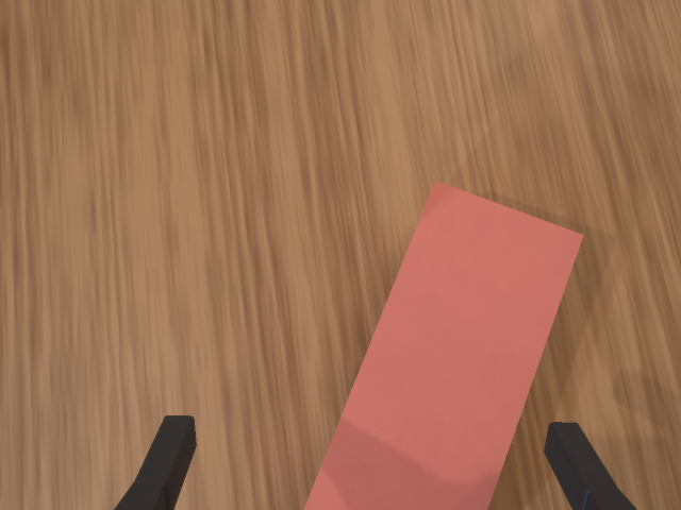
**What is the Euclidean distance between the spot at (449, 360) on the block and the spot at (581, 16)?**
16.5 cm

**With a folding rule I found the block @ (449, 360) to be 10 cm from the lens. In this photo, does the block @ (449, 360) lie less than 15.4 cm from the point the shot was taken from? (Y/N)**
Y

